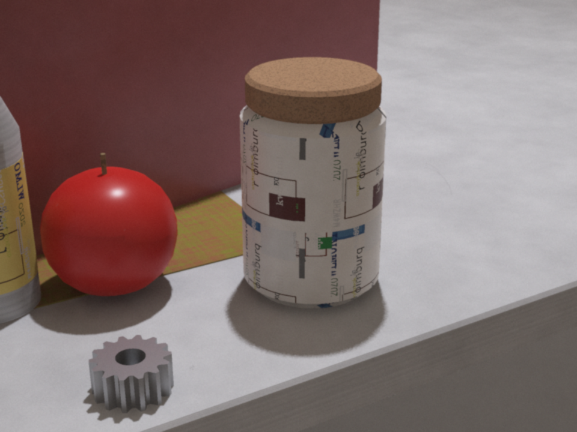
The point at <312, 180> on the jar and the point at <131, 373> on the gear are 117 mm apart.
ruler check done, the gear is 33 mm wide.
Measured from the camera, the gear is 356 mm away.
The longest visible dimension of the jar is 122 mm.
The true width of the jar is 67 mm.
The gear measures 33 mm across.
